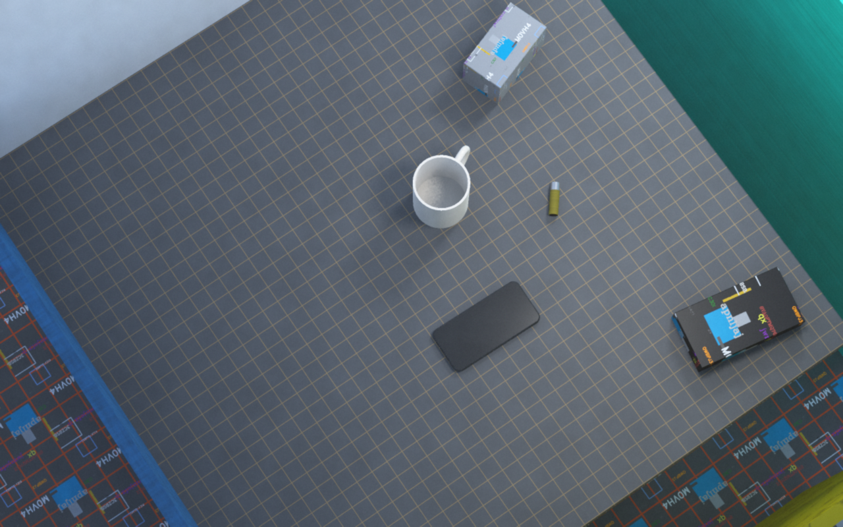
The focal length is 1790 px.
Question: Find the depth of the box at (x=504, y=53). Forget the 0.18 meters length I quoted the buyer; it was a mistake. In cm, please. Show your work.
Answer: Real size ~ 13.6 cm
Edges: (476, 89), (531, 16)
Size in pixels = sqrt((531 - 476)**2 + (89 - 16)**2) = 91 px
Distance = focal length * real size / size in pixels = 1790 * 13.6 / 91 = 267.5 cm
